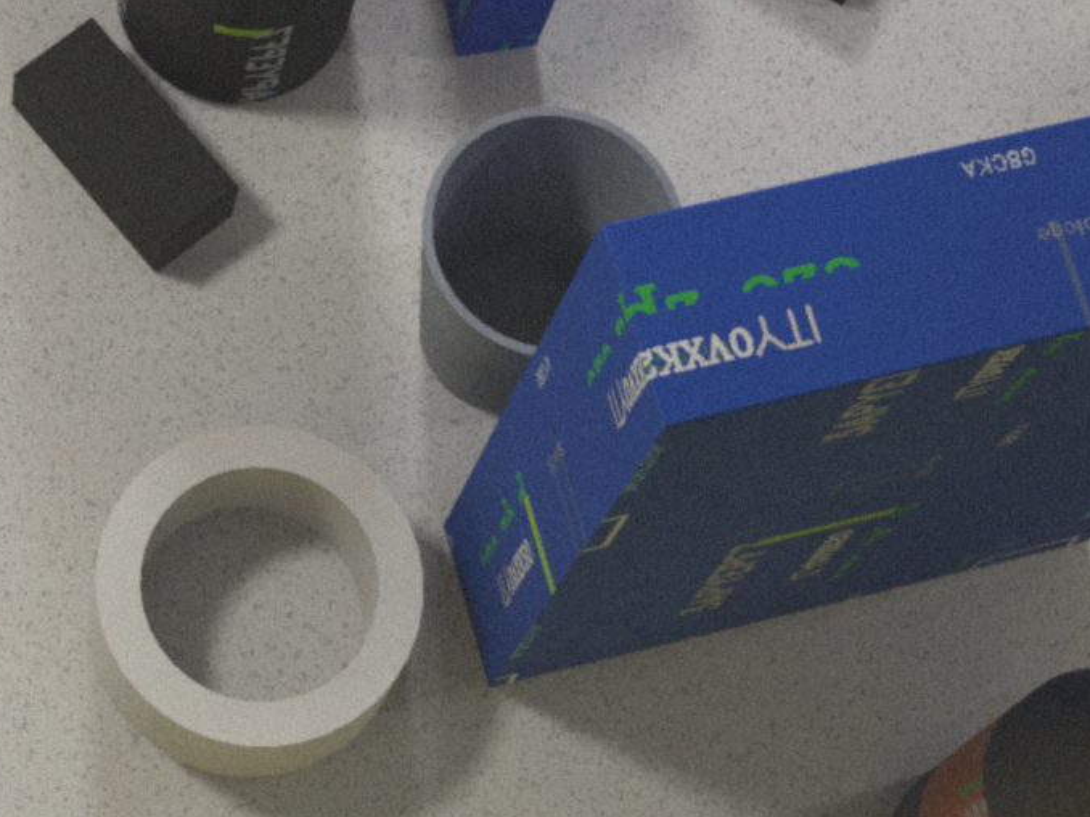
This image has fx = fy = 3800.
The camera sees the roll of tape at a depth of 1.2 m.
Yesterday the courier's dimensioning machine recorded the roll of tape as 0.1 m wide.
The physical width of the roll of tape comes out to 0.1 m.
